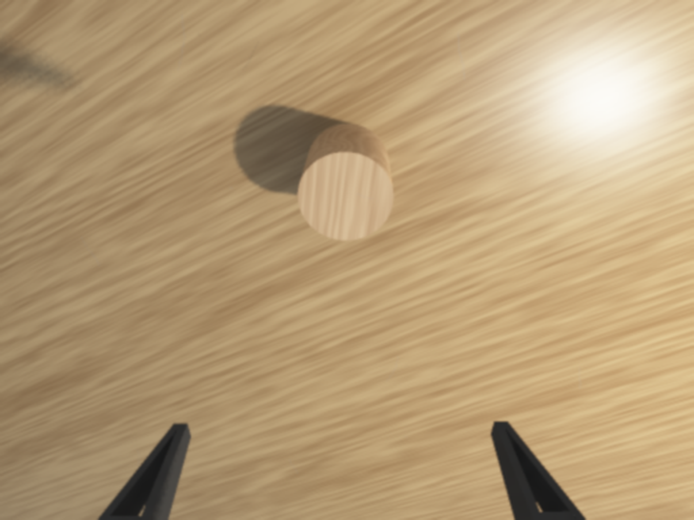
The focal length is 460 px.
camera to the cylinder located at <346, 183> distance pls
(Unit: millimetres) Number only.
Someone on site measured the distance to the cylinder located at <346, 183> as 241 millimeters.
241
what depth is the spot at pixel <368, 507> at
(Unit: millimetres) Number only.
493
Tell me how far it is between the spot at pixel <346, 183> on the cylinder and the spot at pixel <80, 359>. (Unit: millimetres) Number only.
297
